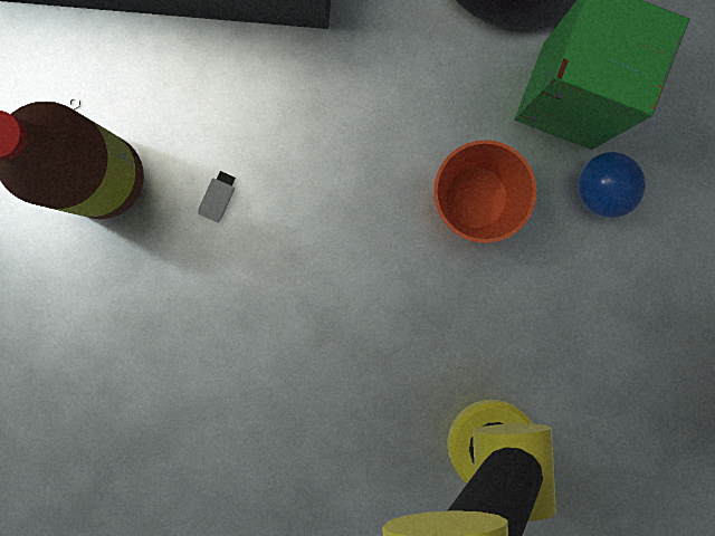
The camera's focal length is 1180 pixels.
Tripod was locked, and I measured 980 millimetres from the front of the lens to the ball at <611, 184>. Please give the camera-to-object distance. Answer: 980 millimetres
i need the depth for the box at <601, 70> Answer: 821 millimetres
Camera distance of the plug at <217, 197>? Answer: 1028 millimetres
